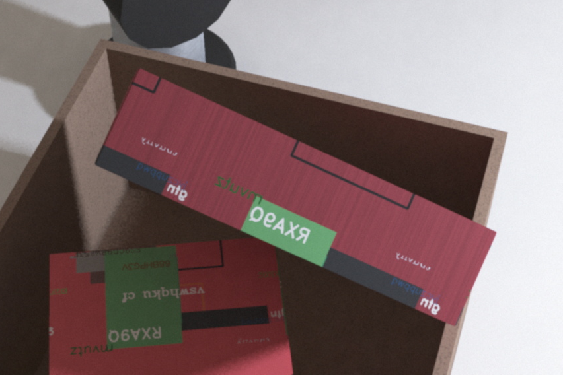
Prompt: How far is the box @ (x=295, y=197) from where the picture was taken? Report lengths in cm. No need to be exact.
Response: About 61 cm.

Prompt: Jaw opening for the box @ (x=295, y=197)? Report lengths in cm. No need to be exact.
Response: About 5 cm.

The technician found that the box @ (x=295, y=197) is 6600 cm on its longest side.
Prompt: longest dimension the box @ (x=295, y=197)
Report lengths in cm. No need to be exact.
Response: It looks closer to 21 cm, so I'd double-check that 6600 cm.

